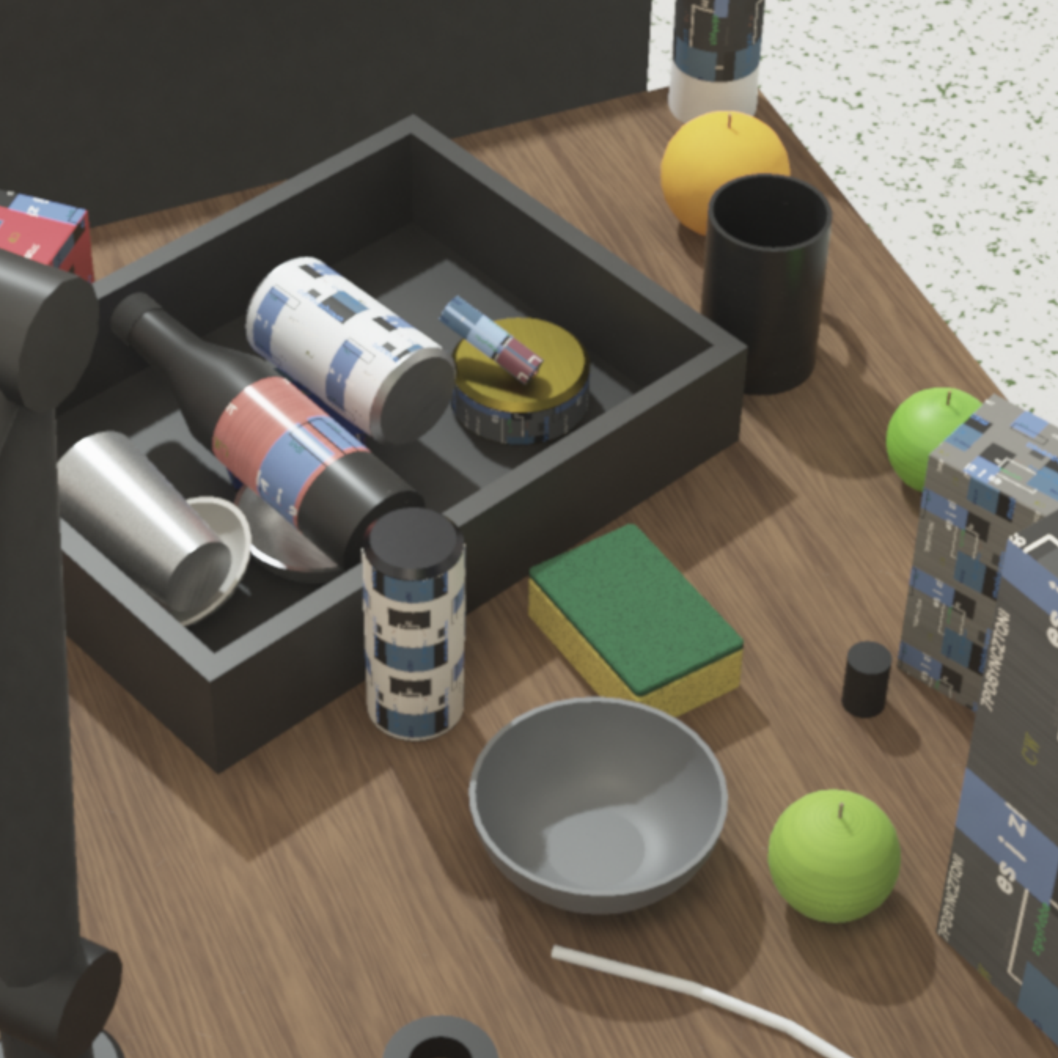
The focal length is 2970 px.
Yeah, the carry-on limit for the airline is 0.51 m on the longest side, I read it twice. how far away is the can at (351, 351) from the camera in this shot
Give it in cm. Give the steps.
Real size ≈ 6.4 cm
Edge pixels: (317, 395), (383, 306)
Apparent size = √((383 − 317)² + (395 − 306)²) = 111 px
Depth = focal length × real size ÷ apparent size = 2970 × 6.4 ÷ 111 = 171.2 cm
